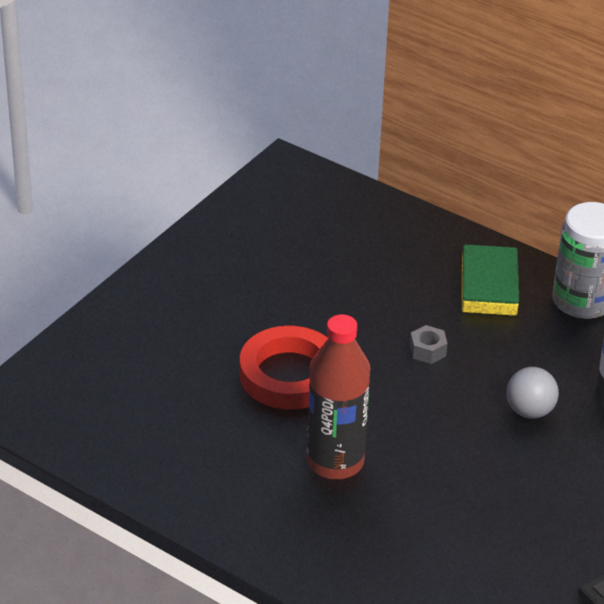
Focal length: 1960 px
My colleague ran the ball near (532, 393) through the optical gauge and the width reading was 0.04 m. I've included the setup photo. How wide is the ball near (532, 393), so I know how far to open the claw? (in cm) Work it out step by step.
Actual span ~ 4.0 cm (your figure)
There's nothing to calculate: the width is 4.0 cm.
